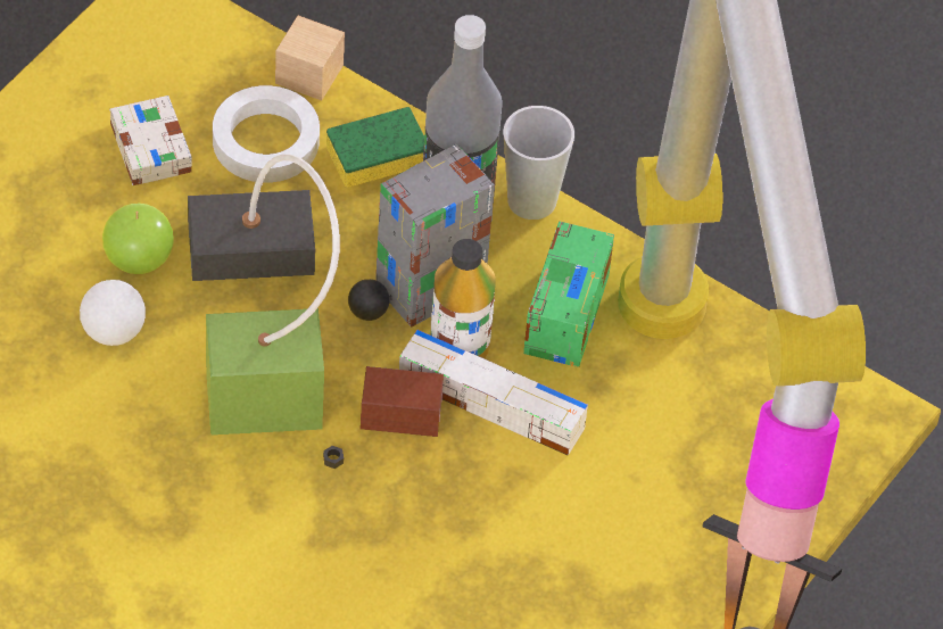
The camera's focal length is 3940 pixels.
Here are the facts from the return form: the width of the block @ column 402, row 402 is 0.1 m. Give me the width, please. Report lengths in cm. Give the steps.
True span = 10.0 cm (given)
There's nothing to calculate: the width is 10.0 cm.
